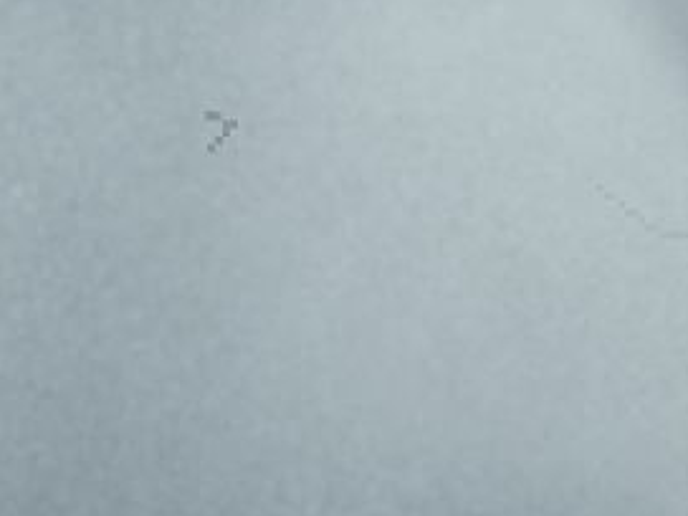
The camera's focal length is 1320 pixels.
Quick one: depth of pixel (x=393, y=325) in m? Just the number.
0.12
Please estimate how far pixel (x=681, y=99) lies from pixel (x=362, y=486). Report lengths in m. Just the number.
0.05
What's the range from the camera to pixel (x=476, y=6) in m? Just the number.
0.128
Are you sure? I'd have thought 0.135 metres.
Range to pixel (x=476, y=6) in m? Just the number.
0.128
